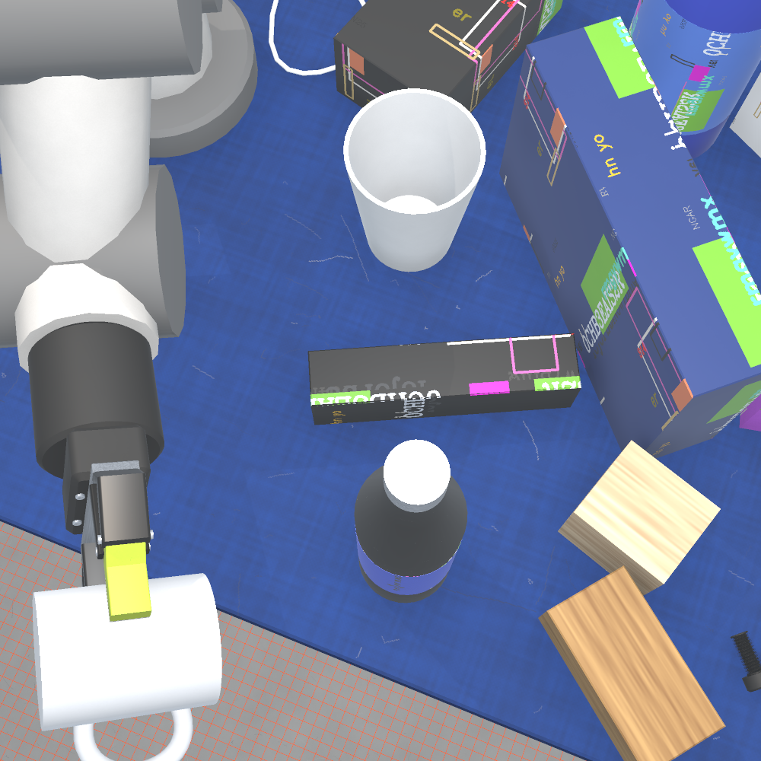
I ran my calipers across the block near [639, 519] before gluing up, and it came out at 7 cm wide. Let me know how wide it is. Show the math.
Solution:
Physical span ≈ 7.0 cm (from the question)
There's nothing to calculate: the width is 7.0 cm.
